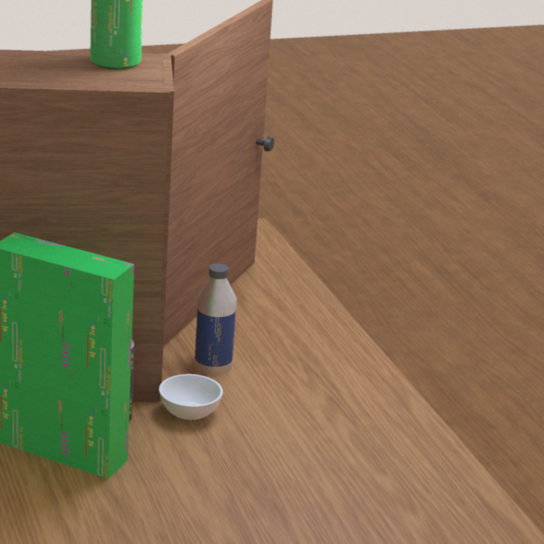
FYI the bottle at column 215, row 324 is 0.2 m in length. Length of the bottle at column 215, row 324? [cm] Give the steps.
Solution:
Physical span ≈ 20.0 cm (from the question)
No estimate is needed, so the answer is 20.0 cm.
